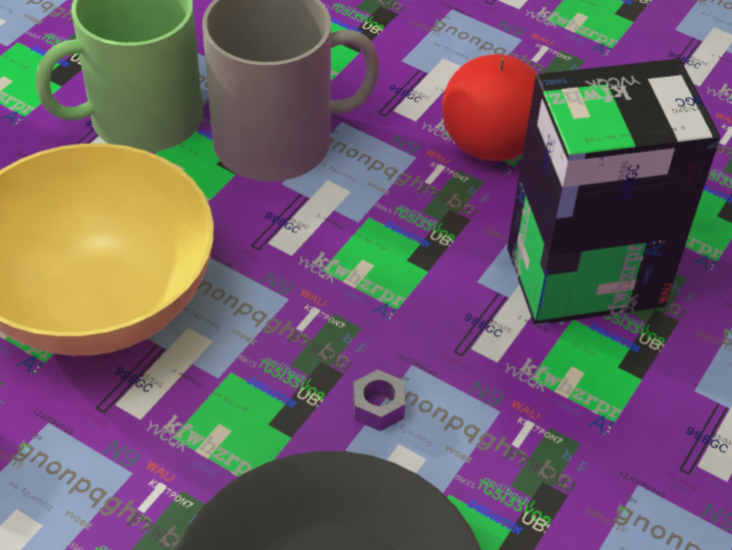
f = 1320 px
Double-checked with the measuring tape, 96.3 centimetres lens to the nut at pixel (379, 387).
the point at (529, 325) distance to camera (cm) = 101.5
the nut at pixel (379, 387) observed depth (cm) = 96.3
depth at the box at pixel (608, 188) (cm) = 90.8
